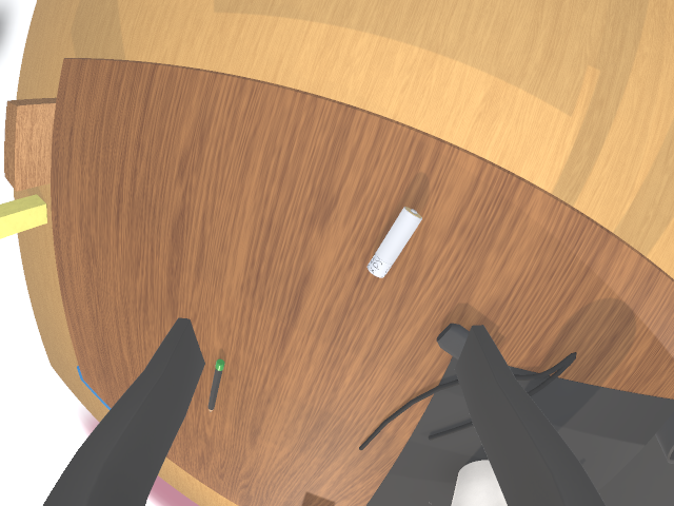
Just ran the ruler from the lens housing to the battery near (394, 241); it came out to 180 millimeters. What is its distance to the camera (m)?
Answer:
0.18
